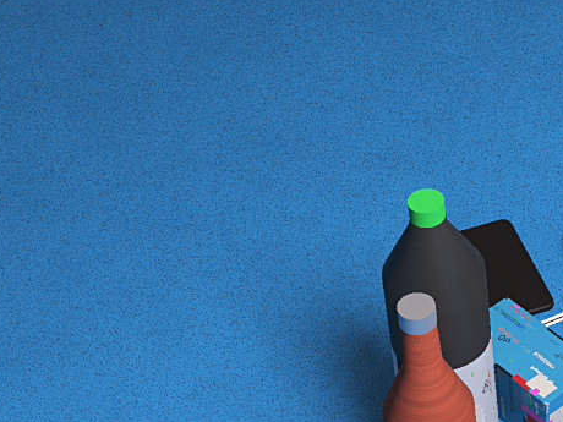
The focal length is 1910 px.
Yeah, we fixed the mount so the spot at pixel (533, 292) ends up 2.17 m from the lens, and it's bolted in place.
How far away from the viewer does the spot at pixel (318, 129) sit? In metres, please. About 2.46 m.
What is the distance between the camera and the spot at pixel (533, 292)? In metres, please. 2.17 m.
